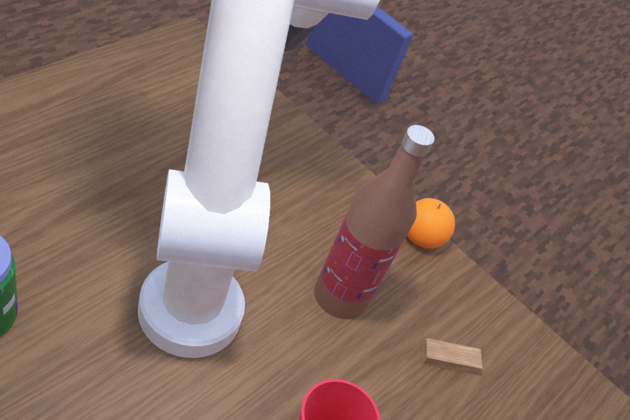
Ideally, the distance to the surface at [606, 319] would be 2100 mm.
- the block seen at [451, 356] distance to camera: 973 mm
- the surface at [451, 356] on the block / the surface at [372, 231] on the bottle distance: 228 mm
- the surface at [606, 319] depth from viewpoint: 2406 mm
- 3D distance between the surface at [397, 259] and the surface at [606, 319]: 1576 mm
